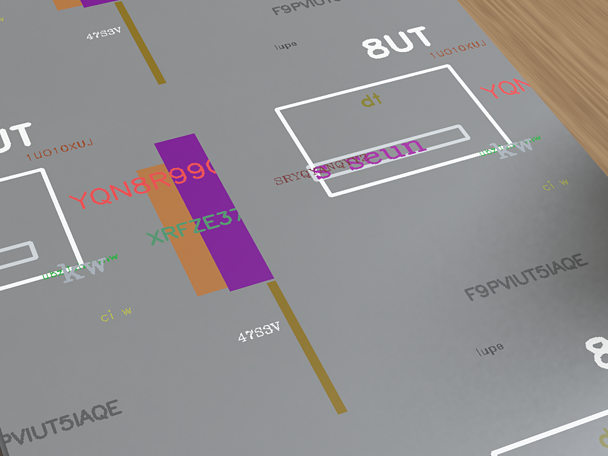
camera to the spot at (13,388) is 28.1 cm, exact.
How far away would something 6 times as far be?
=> 168.6 cm
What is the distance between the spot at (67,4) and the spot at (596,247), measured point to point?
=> 17.7 cm
